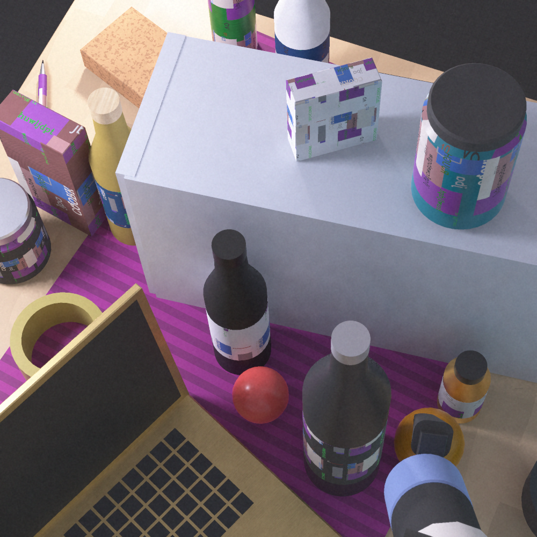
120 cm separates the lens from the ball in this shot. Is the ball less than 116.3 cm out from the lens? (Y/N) N.
